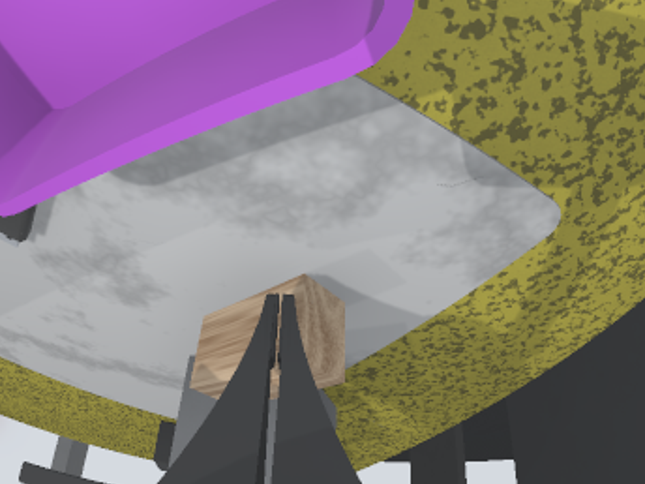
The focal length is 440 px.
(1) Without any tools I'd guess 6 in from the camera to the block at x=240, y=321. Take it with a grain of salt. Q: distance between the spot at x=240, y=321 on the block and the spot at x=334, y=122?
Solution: 3.5 in
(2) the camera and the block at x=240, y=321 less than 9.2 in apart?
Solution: yes
